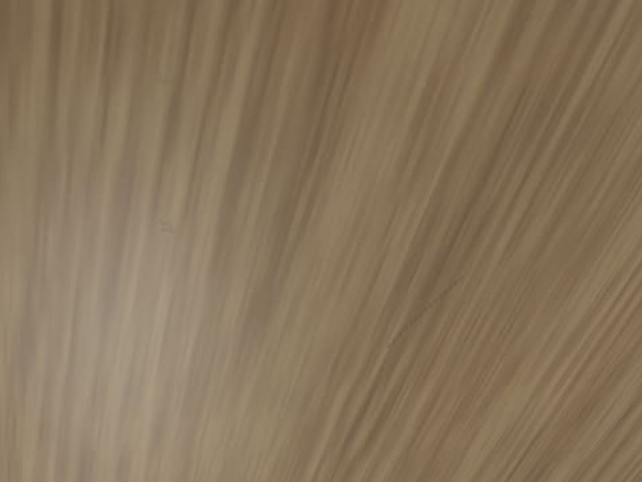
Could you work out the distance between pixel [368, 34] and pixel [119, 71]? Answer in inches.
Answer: 1.4 inches
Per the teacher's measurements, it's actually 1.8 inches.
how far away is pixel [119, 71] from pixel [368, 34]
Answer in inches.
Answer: 1.8 inches
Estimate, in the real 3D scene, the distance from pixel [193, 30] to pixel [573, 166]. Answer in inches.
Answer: 3.5 inches
